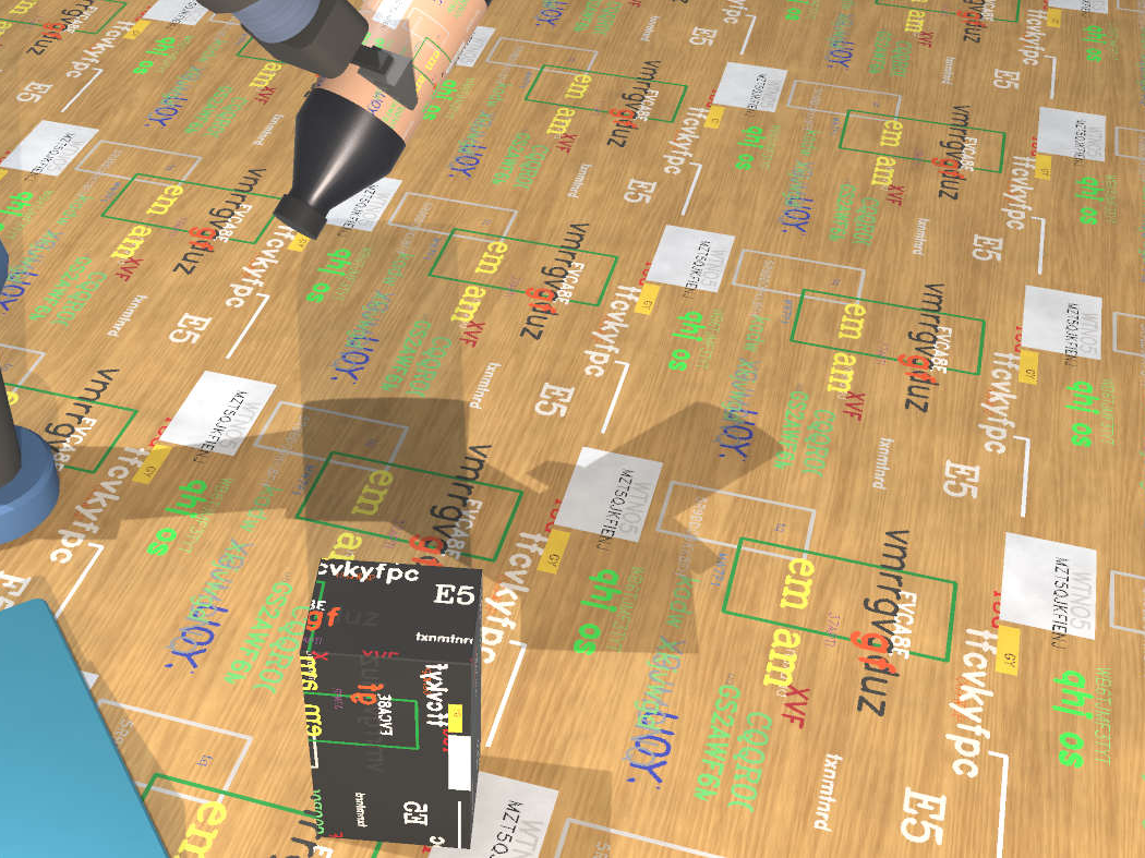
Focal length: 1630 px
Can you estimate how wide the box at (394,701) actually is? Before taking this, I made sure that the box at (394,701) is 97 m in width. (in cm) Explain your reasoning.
97 m can't be right, so I'll go by the picture.
Distance ≈ 89.4 cm
Edges: (305, 702), (480, 704)
Size in pixels = √((480 − 305)² + (704 − 702)²) = 175 px
Physical size = distance × size in pixels / focal length = 89.4 × 175 / 1630 = 9.6 cm
